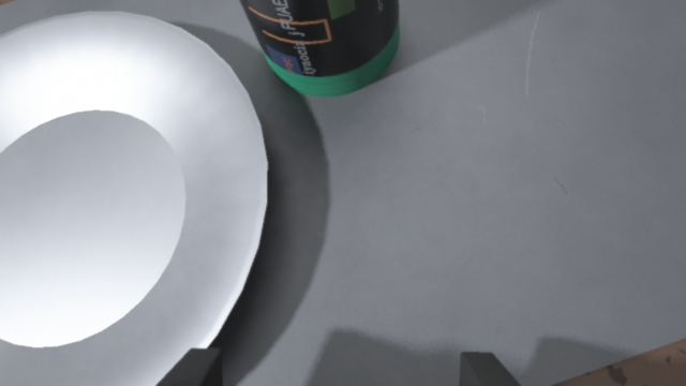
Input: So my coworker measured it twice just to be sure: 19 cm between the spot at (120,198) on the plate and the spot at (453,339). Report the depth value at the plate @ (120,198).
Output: approx. 26.5 cm
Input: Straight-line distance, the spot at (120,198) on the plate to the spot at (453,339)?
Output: 19 cm
